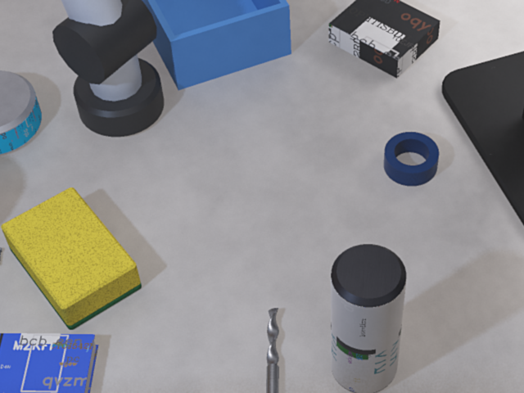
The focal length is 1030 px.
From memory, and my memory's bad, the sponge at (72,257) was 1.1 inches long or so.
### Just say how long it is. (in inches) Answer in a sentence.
My estimate is 4.3 inches.

